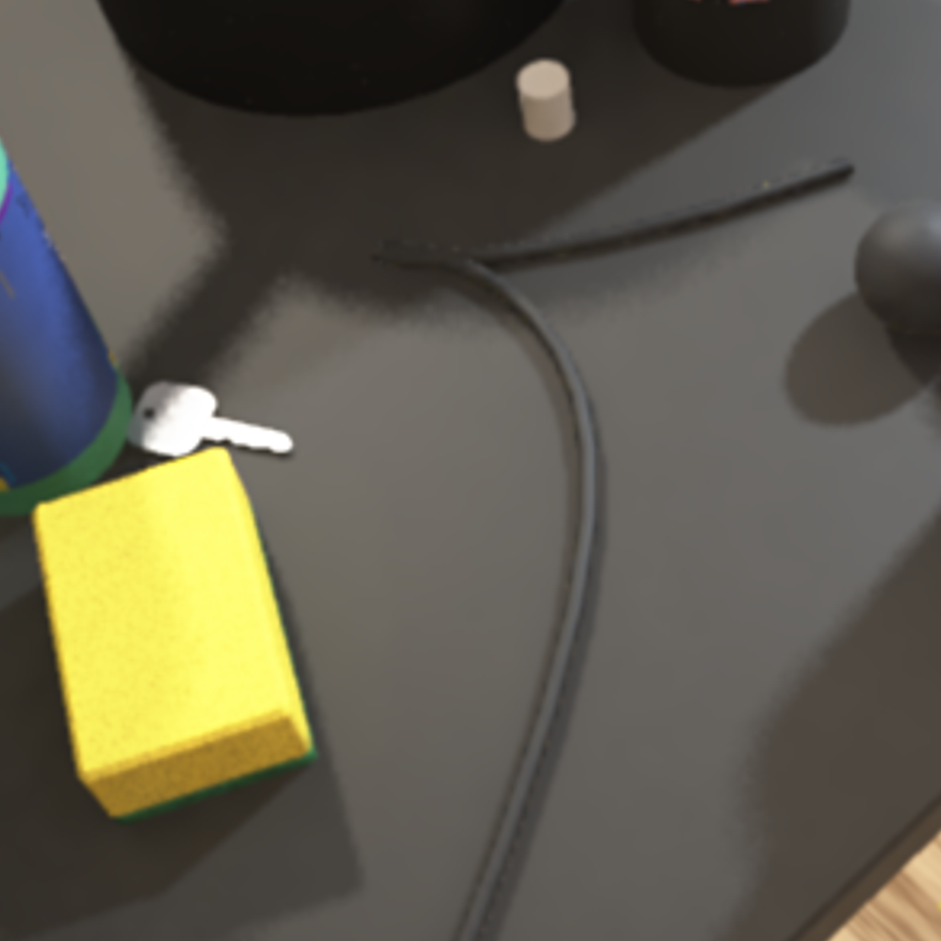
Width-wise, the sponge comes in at 0.059 m.
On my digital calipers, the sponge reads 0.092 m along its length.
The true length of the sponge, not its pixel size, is 0.092 m.
